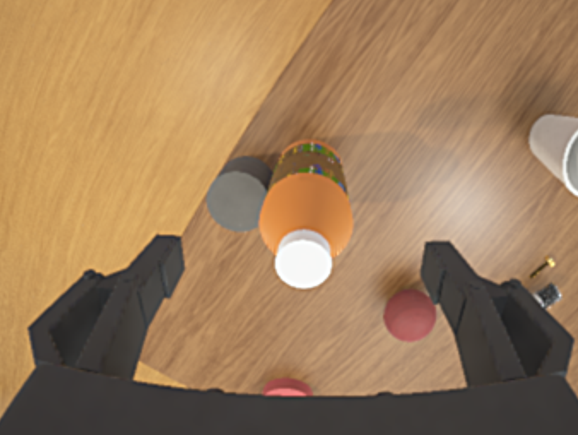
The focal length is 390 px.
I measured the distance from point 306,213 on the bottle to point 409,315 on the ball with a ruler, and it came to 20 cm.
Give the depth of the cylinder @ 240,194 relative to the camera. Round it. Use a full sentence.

The camera sees the cylinder @ 240,194 at a depth of 33 cm.

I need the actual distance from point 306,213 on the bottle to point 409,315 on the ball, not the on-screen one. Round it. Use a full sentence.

From point 306,213 on the bottle to point 409,315 on the ball it is 20 cm.

